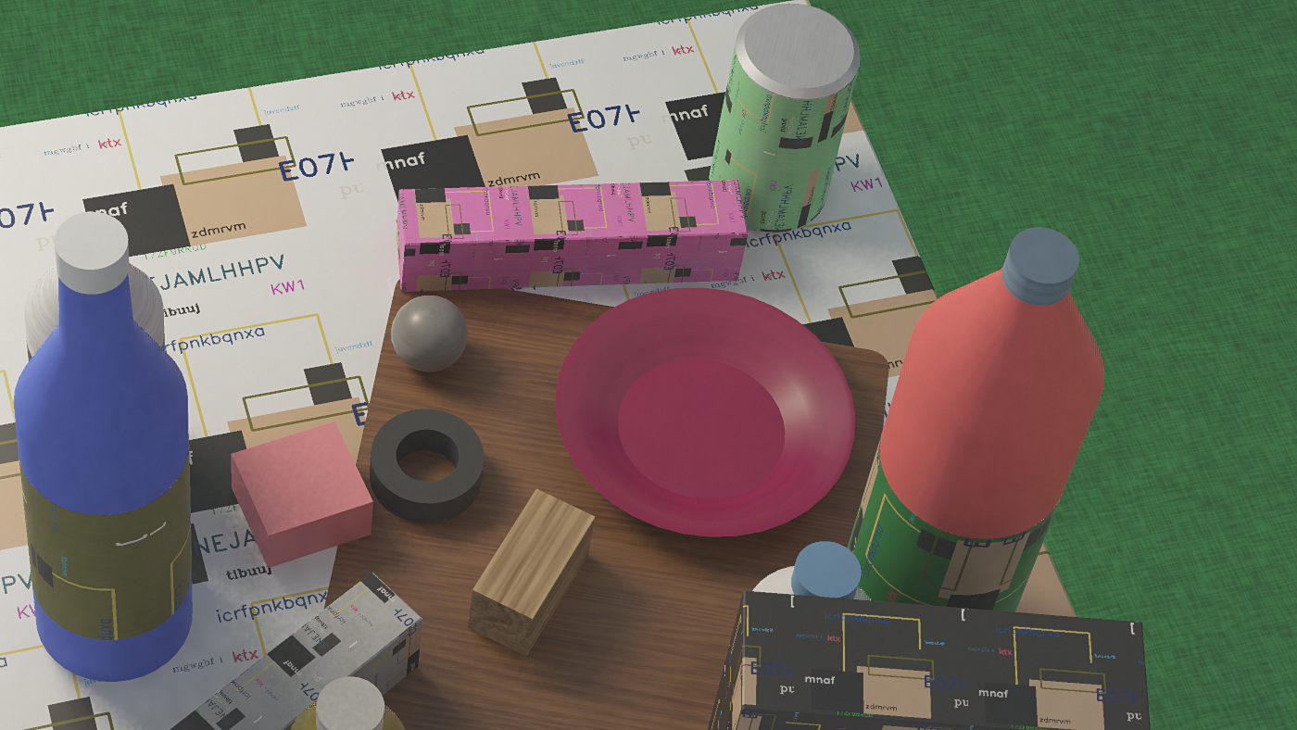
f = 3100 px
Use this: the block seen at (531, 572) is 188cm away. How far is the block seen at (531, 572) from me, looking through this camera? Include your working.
Distance from the camera ≈ 188.0 cm (from the question)
There's nothing to calculate: the depth is 188.0 cm.
